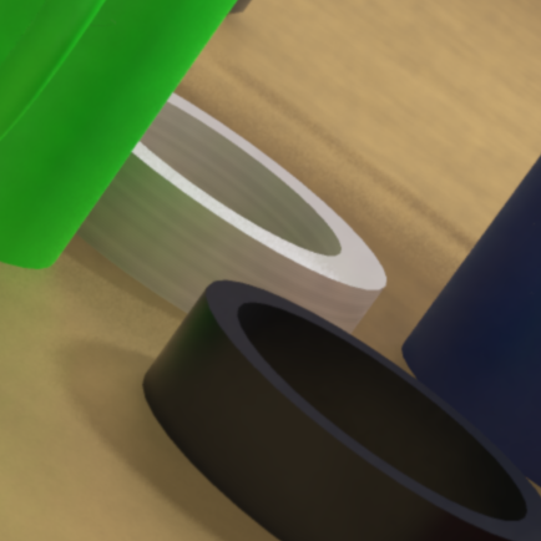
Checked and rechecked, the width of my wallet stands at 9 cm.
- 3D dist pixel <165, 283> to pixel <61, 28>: 13 cm.
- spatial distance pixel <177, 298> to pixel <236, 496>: 12 cm.
